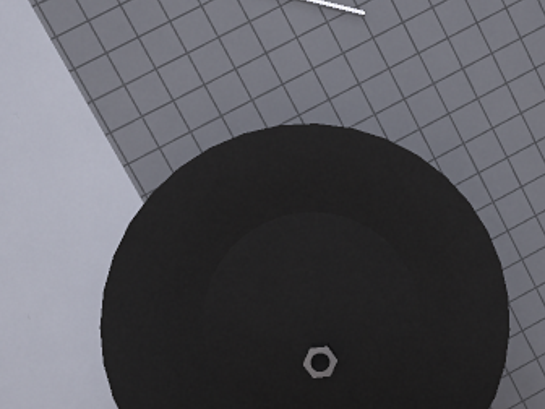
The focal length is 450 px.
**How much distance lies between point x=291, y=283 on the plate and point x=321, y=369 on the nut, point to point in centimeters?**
4.9

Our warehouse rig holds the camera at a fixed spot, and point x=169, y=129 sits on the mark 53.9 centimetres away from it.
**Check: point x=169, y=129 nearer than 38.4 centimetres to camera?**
No

